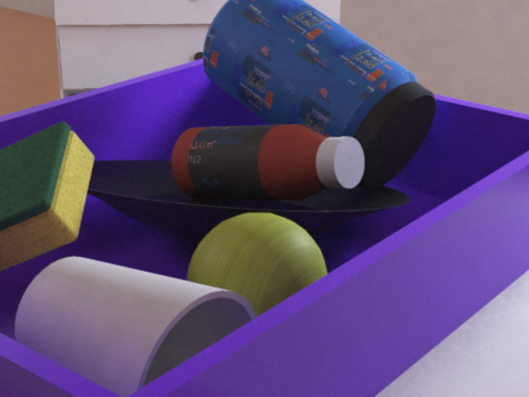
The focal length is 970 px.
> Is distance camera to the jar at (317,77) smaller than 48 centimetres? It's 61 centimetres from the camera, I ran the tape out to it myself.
no
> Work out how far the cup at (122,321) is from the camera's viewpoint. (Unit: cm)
That's 40 centimetres.
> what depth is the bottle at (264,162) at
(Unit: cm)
It's 58 centimetres away.
